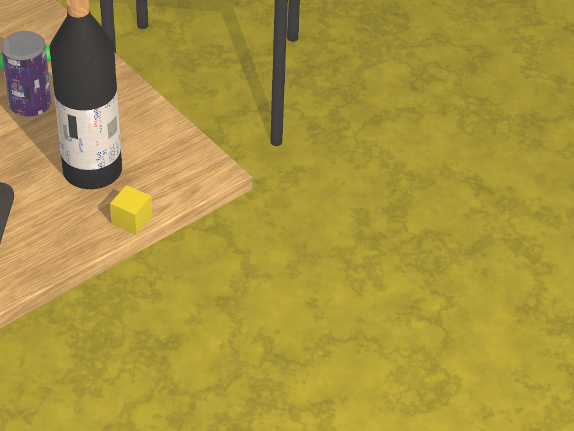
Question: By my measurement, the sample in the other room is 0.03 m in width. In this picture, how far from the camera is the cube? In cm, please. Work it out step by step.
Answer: Real size ≈ 6.2 cm
Edge pixels: (111, 201), (150, 218)
Size in the image = √((150 − 111)² + (218 − 201)²) = 43 px
Focal length ≈ 1480 px
Depth = focal length × real size / size in the image = 1480 × 6.2 / 43 = 213.4 cm
